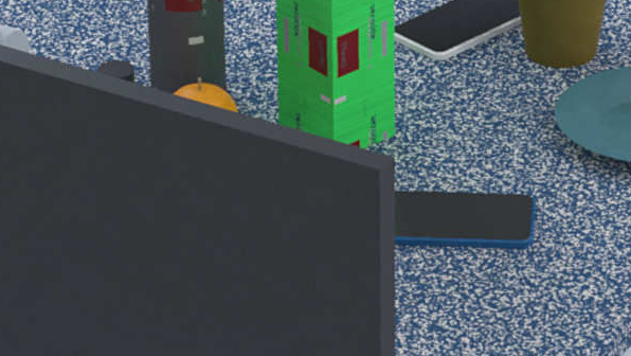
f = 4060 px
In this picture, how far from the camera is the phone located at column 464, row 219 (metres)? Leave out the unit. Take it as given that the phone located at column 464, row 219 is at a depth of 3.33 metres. 3.33
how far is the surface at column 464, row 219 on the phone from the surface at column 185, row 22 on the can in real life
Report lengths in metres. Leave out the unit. 0.32
